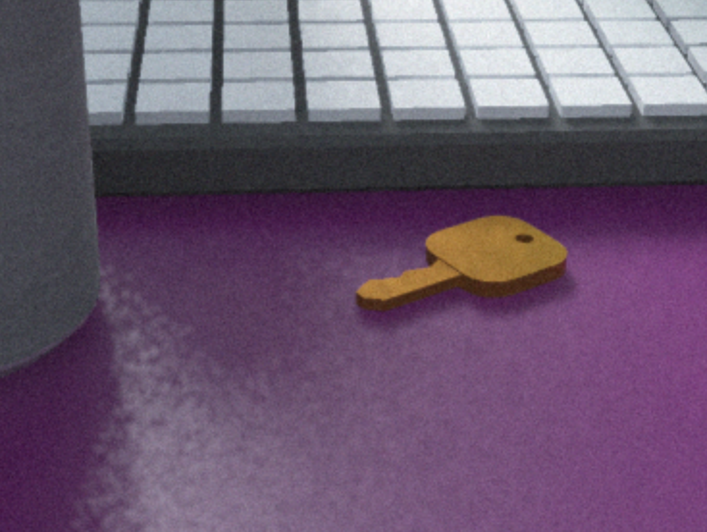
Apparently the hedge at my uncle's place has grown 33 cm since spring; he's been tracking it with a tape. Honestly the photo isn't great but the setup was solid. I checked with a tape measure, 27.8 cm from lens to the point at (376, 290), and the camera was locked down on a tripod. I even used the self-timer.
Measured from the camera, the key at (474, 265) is 28.5 cm away.
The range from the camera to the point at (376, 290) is 27.8 cm.
